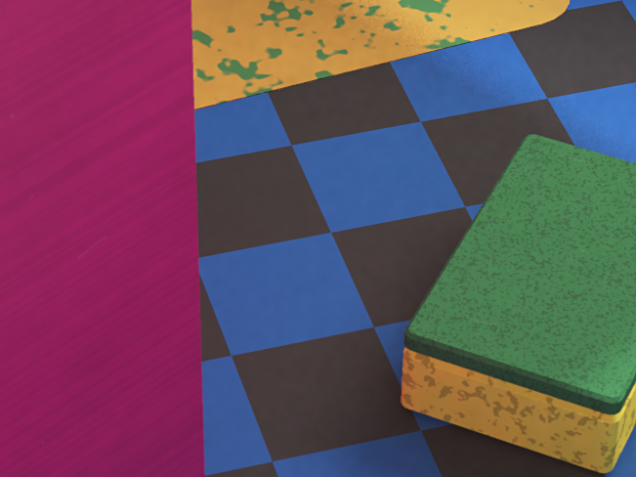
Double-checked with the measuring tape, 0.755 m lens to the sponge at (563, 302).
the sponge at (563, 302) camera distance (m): 0.755
